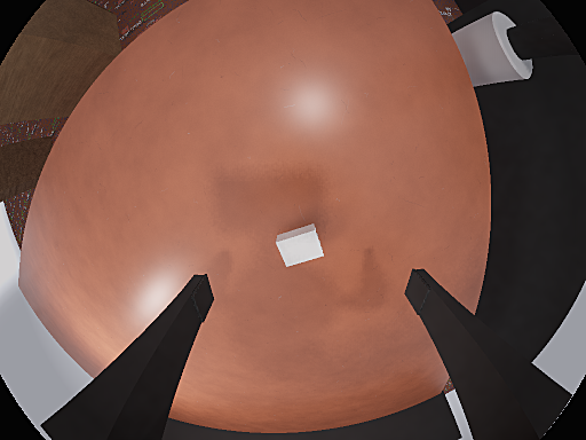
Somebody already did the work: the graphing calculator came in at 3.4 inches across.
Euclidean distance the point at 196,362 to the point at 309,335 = 8.3 inches.
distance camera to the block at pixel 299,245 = 6.3 inches.
